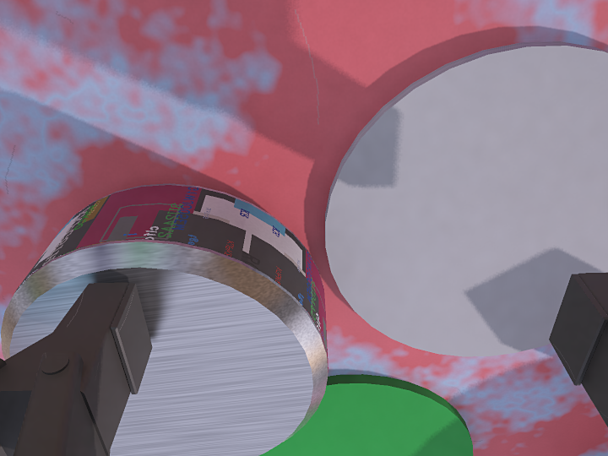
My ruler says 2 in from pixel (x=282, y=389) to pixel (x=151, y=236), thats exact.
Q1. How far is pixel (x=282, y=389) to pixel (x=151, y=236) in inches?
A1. 2

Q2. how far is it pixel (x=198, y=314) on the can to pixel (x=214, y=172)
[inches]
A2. 1.5

